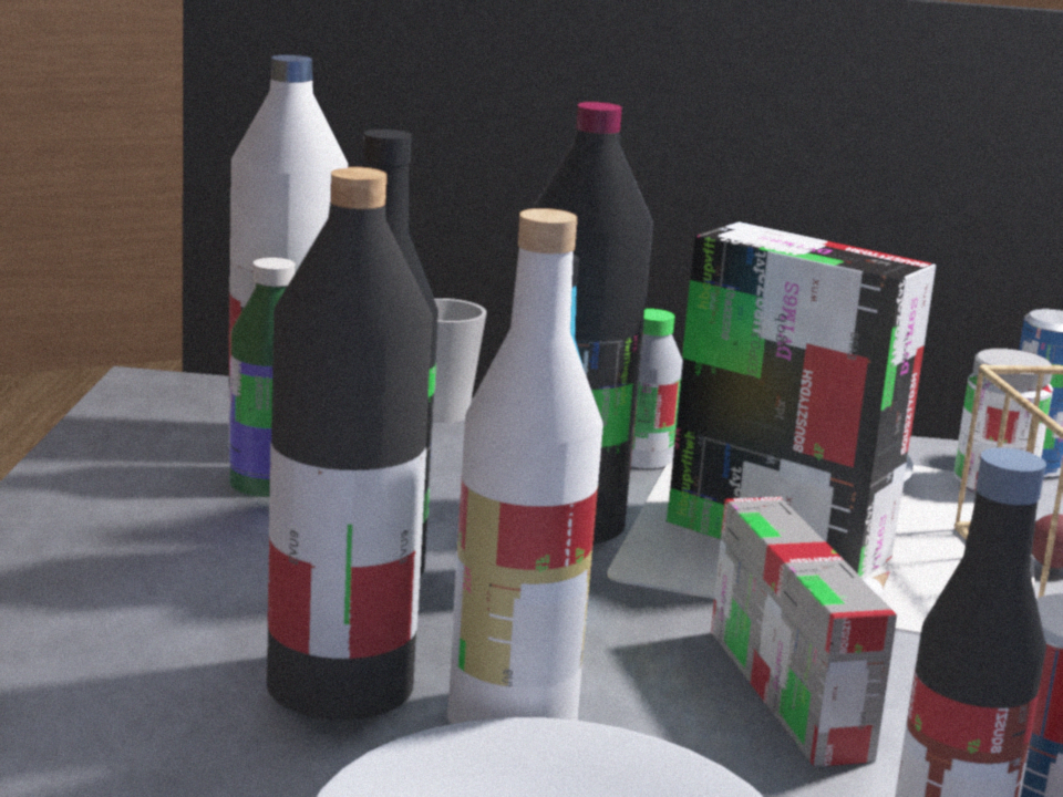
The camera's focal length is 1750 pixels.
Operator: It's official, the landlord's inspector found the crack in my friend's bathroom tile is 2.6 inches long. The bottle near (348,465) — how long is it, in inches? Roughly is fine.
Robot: 12
